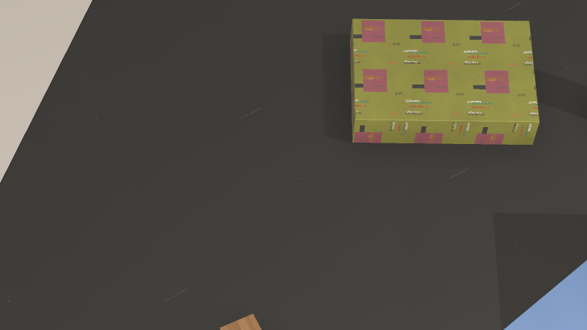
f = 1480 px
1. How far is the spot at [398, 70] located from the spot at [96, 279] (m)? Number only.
0.41
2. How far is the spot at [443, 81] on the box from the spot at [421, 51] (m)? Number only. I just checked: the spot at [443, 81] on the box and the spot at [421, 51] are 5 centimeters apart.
0.05
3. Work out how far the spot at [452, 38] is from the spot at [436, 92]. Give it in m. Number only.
0.08
